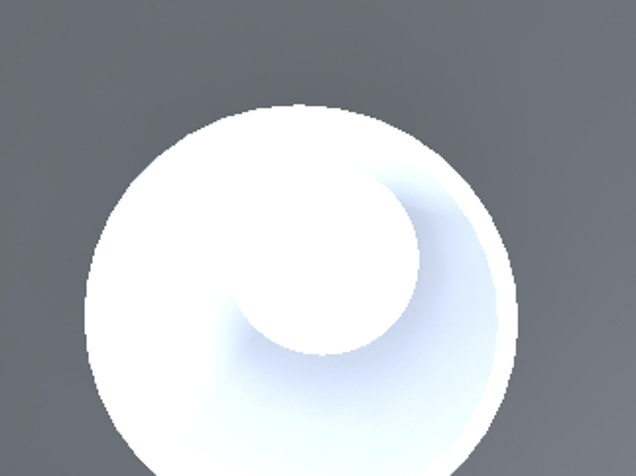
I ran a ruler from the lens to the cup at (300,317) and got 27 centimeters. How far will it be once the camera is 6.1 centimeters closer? 20.9 centimeters.
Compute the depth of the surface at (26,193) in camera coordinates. 27.4 centimeters.
